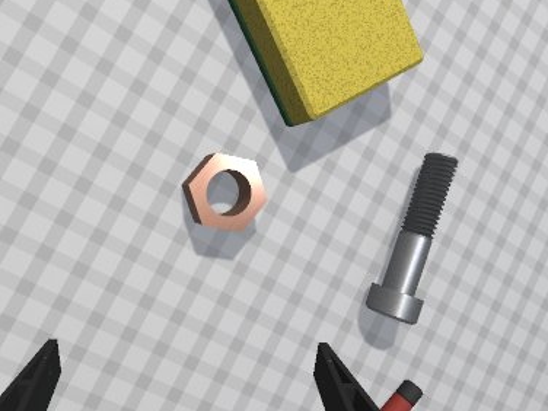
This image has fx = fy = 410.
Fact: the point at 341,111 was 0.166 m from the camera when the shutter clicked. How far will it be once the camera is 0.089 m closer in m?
0.077 m
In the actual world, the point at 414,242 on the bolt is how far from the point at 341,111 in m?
0.056 m
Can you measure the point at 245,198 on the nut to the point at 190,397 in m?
0.075 m
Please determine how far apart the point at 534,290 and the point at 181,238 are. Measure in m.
0.165 m
